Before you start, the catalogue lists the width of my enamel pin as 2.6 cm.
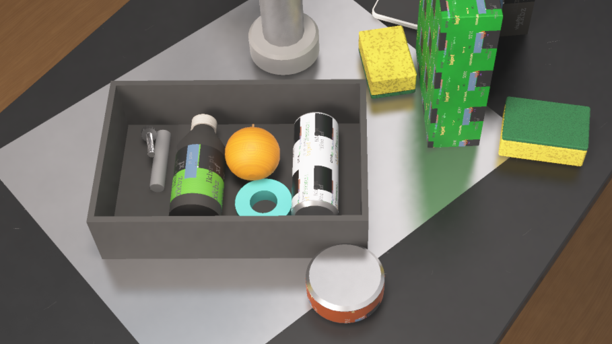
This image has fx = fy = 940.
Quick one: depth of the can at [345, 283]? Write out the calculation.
Physical span ≈ 8.3 cm
Opposite edges: (306, 283), (384, 283)
Span in the image = 384 - 306 = 78 px
Depth = focal length · physical span / span in the image = 940 · 8.3 / 78 = 100.0 cm
